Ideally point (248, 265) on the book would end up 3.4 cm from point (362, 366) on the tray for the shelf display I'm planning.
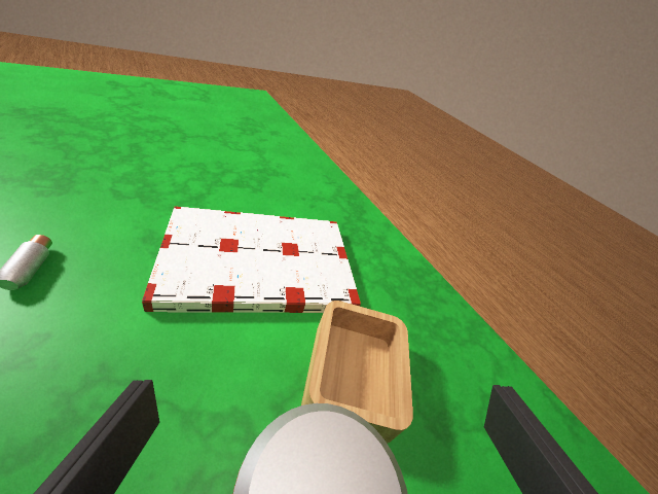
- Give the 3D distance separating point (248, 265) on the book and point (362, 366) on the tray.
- 14.5 cm
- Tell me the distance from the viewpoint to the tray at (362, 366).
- 26.2 cm
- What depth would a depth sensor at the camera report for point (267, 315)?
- 28 cm
